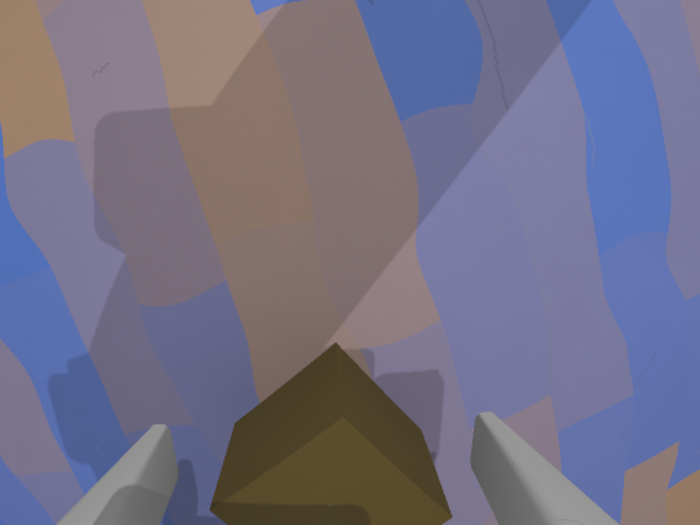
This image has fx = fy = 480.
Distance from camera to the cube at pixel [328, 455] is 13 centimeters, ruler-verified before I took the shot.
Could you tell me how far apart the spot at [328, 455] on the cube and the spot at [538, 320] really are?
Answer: 10.5 centimeters
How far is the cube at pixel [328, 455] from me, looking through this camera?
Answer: 13 centimeters
